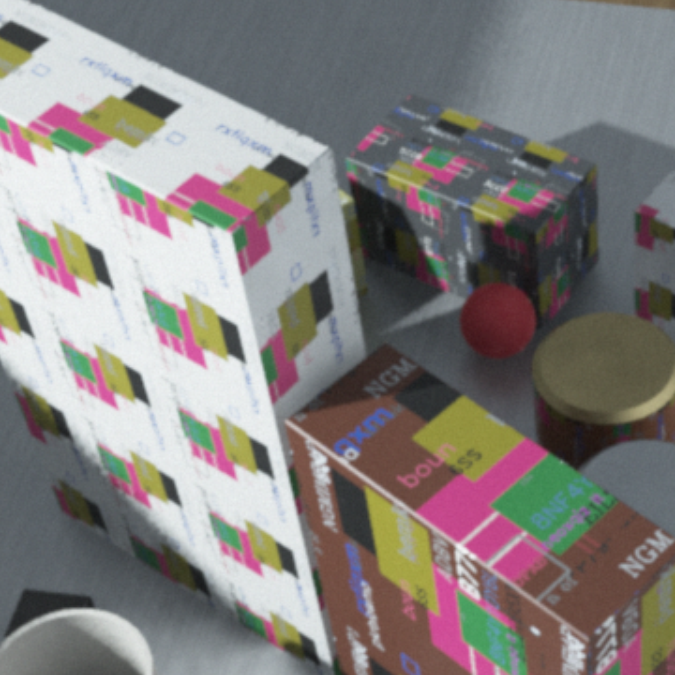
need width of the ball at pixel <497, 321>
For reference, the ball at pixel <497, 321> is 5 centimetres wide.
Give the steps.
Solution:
Physical span = 5.0 cm (given)
So the width is 5.0 cm.
